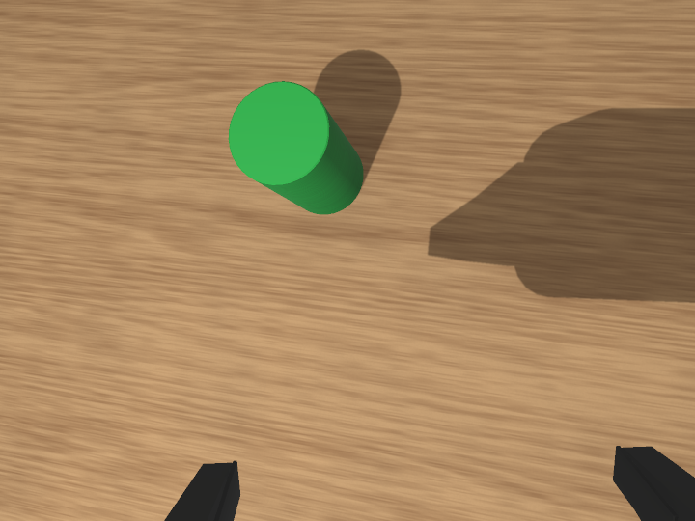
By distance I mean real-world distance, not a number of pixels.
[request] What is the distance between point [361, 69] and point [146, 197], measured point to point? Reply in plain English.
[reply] A straight line from point [361, 69] to point [146, 197] would be 13.1 centimetres long.
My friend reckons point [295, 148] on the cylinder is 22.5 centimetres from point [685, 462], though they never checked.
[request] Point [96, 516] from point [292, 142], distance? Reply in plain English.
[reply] The vector from point [96, 516] to point [292, 142] has a length of 22.5 centimetres.
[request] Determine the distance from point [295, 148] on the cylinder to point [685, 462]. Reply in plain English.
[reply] From point [295, 148] on the cylinder to point [685, 462] it is 20.9 centimetres.
